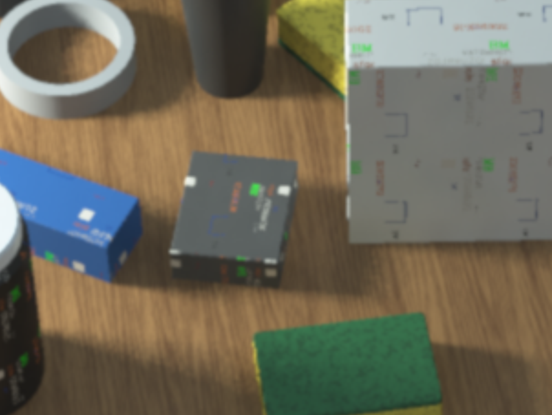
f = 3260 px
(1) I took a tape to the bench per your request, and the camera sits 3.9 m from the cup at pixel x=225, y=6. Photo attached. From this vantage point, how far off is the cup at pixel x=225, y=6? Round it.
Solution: 3.9 m.
